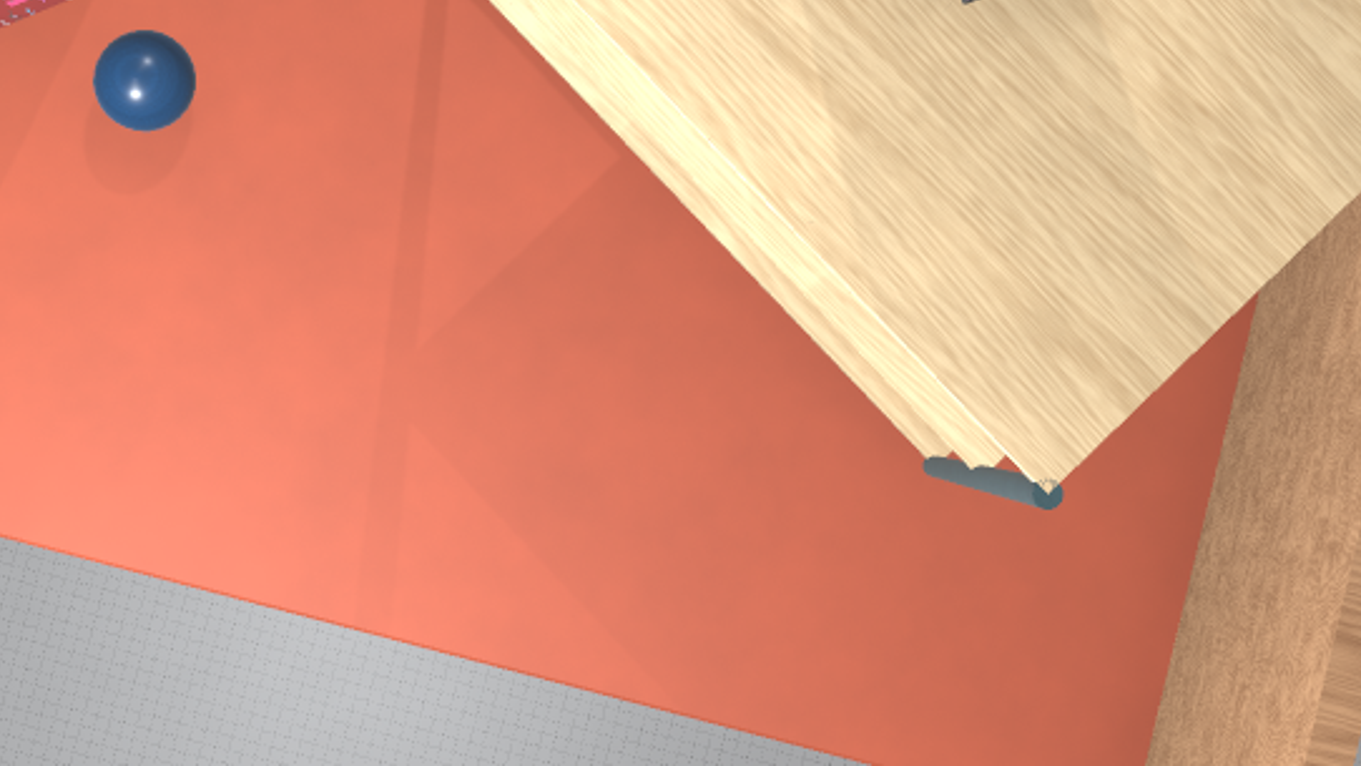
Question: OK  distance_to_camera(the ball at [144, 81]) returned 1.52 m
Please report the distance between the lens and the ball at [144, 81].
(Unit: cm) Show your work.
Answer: Distance from the camera ≈ 152.0 cm (as stated)
There's nothing to calculate: the depth is 152.0 cm.
